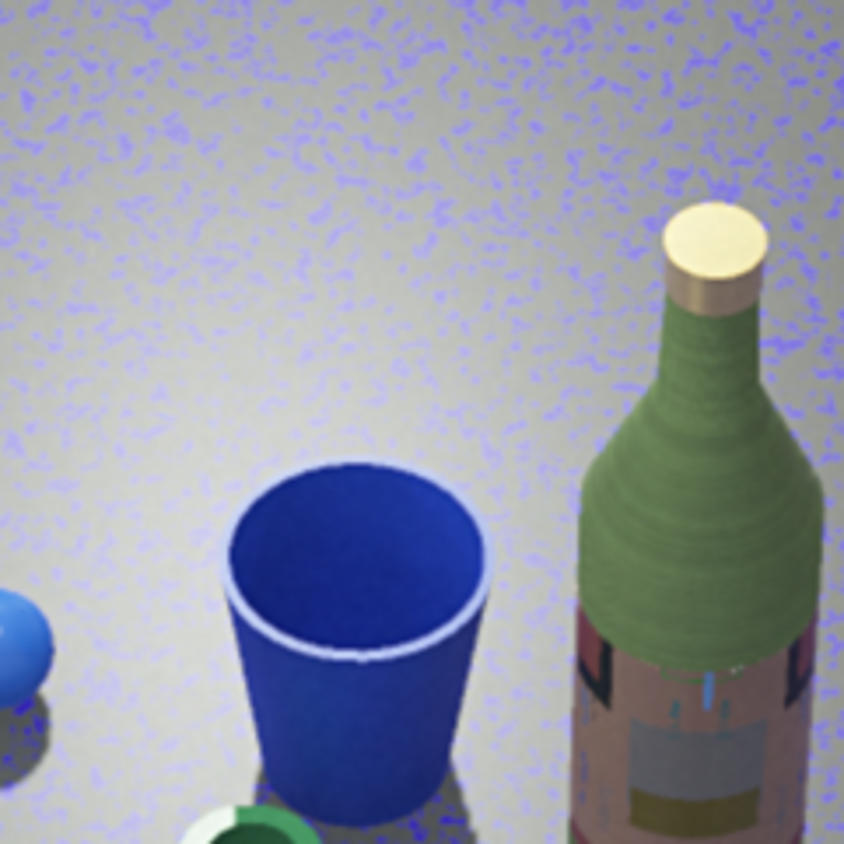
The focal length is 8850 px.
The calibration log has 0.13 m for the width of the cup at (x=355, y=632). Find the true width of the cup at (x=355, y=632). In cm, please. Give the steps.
True span = 13.0 cm (your figure)
So the width is 13.0 cm.
